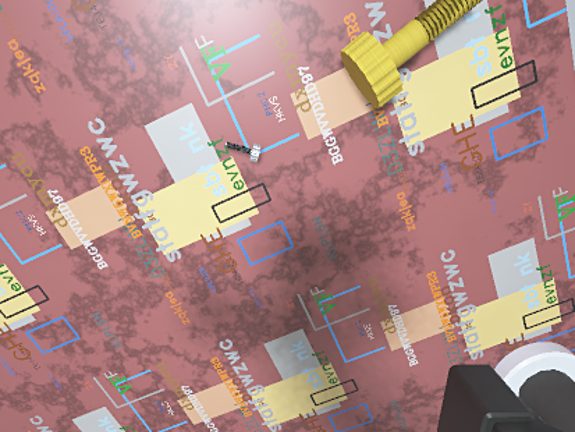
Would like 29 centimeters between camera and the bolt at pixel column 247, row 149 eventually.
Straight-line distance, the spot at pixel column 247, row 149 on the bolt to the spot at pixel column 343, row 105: 8.3 centimeters.
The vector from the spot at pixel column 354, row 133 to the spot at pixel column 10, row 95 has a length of 26.6 centimeters.
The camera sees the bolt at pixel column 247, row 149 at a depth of 32.7 centimeters.
